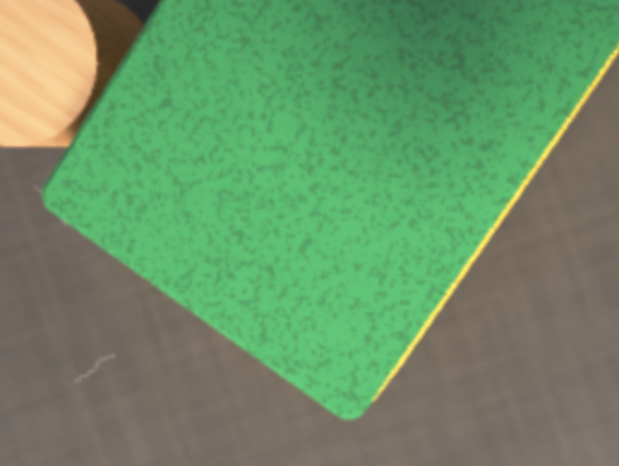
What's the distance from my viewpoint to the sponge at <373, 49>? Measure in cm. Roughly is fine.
Around 18 cm.

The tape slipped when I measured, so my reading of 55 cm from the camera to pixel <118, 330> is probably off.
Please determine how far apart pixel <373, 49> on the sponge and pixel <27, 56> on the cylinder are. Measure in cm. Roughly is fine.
Around 6 cm.

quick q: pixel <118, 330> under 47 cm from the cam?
Yes.

